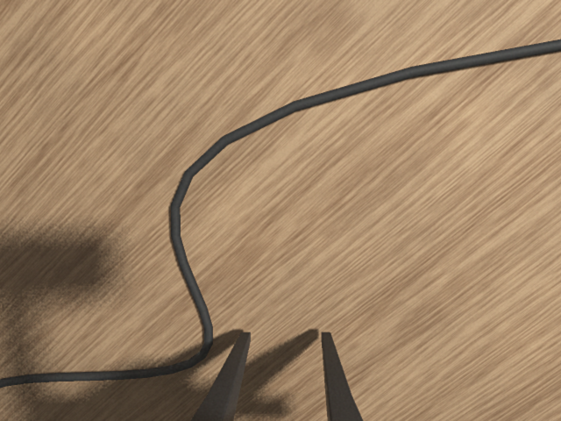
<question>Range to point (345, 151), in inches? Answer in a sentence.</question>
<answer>Along the camera's viewing axis, point (345, 151) is 6.1 inches out.</answer>
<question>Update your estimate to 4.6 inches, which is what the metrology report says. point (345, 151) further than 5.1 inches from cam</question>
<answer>No</answer>
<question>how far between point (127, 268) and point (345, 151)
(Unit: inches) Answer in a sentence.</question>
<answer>A straight line from point (127, 268) to point (345, 151) would be 3.6 inches long.</answer>
